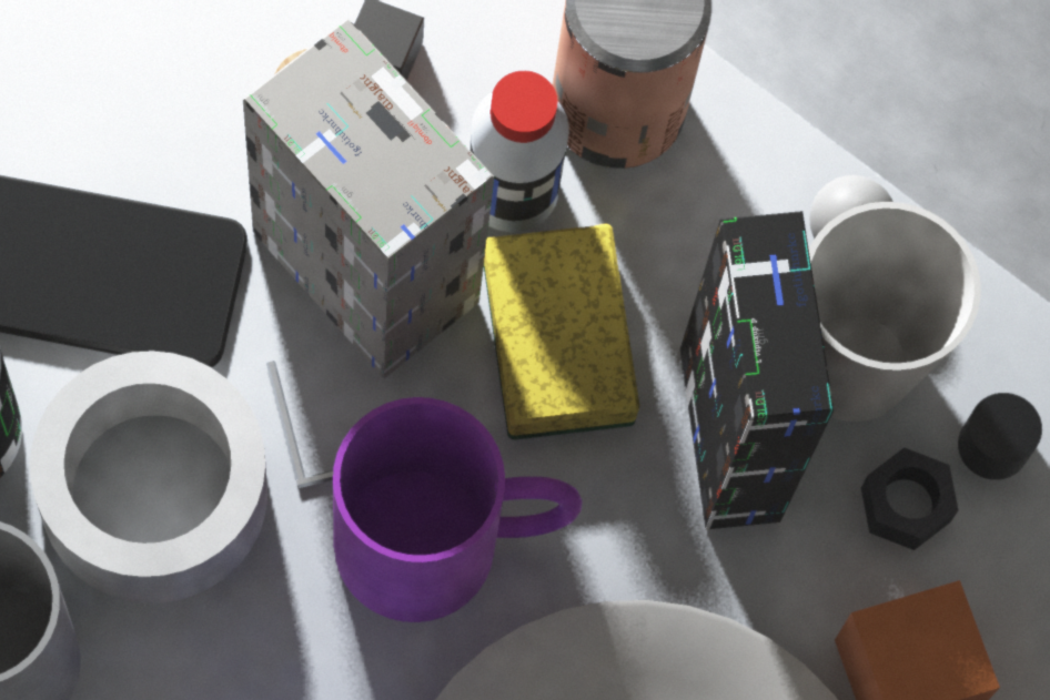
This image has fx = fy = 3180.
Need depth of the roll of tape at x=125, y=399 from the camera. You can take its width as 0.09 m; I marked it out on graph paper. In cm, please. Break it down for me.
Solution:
Physical size ≈ 9.0 cm (given)
Opposite edges: (37, 503), (263, 451)
Size in pixels = √((263 - 37)² + (503 - 451)²) = 232 px
Distance from the camera = focal length · physical size / size in pixels = 3180 · 9.0 / 232 = 123.4 cm
